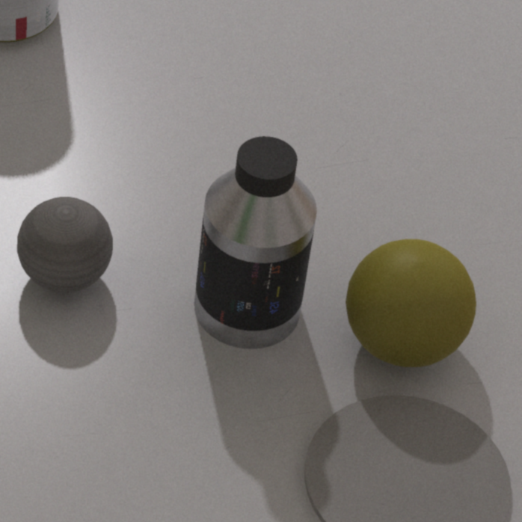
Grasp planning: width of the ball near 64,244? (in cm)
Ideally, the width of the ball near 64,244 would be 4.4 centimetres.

Close to 5 centimetres.

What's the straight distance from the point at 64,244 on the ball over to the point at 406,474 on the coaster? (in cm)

It comes to 21 centimetres.

